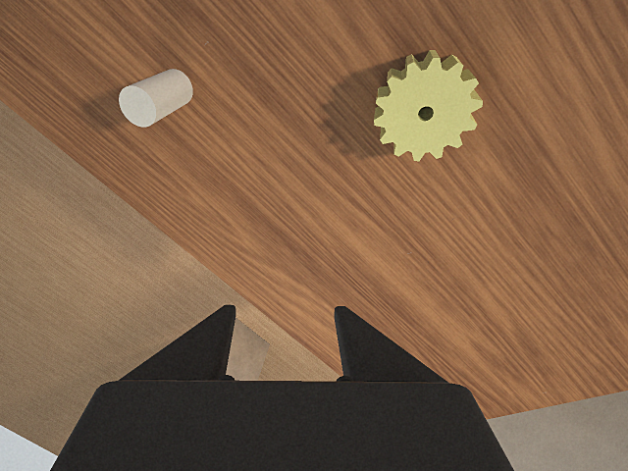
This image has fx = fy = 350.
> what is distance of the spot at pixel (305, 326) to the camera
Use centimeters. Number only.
33.7
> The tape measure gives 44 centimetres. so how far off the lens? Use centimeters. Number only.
44
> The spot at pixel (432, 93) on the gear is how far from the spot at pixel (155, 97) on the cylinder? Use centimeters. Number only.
19
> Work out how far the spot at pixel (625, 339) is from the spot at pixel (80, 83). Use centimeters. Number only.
56.8
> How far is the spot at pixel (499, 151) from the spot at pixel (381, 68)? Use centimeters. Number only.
11.1
